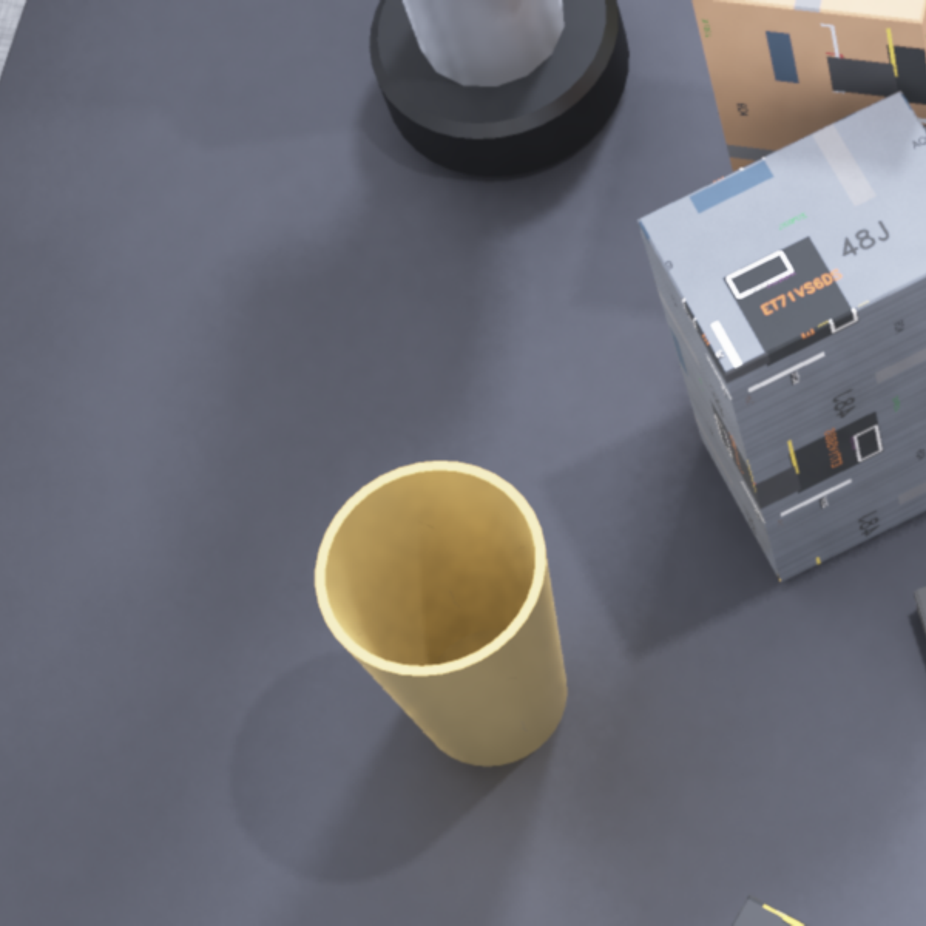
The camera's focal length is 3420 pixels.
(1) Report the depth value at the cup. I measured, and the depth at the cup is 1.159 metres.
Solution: 1.159 metres.
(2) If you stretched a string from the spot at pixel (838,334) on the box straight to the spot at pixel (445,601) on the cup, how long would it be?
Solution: Approx. 0.188 metres.
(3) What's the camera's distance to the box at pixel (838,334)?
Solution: Approx. 1.044 metres.
